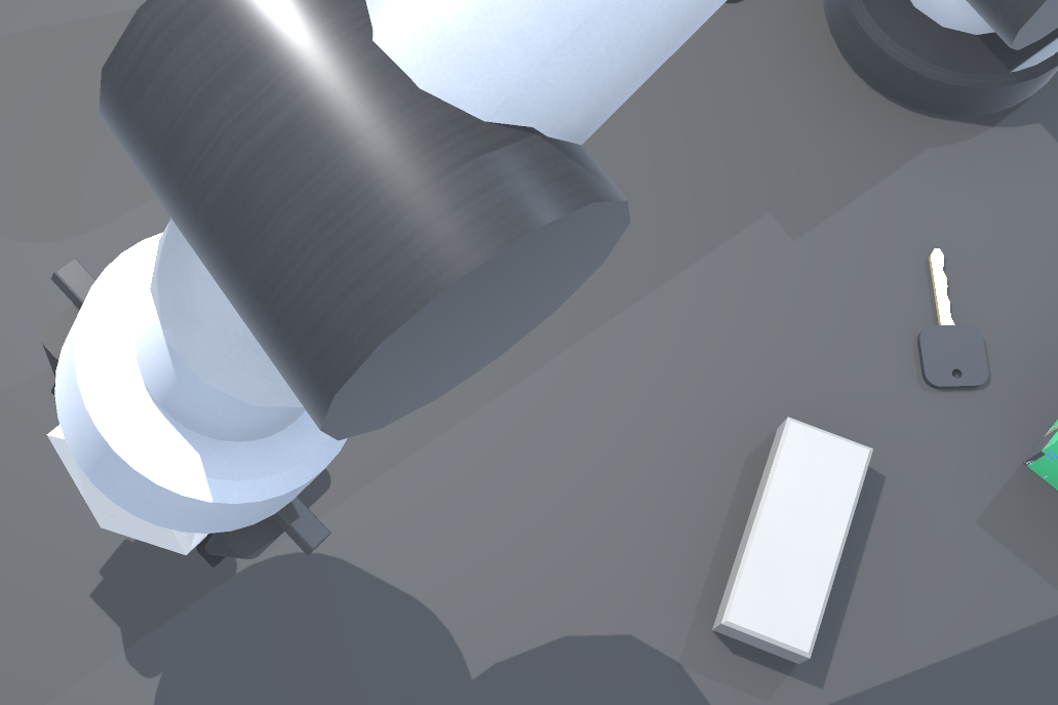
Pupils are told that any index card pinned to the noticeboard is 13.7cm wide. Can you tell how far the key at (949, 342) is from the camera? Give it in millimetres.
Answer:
651 millimetres.
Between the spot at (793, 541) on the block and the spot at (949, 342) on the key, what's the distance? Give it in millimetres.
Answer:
113 millimetres.
